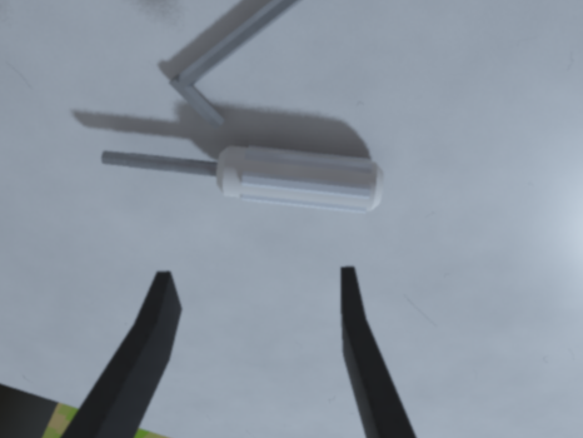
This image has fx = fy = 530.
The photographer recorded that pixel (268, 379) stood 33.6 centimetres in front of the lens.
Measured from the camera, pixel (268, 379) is 33.6 centimetres away.
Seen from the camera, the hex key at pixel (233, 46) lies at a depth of 18.9 centimetres.
